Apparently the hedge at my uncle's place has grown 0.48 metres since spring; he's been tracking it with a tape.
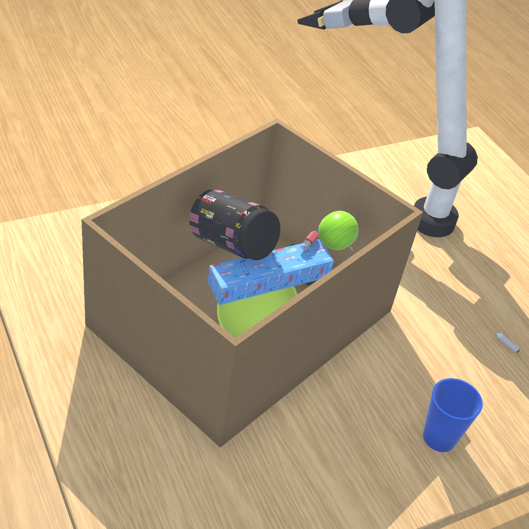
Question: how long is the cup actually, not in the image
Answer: The span of the cup along its longest direction is 0.11 metres.

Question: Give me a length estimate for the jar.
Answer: The span of the jar along its longest direction is 0.14 metres.

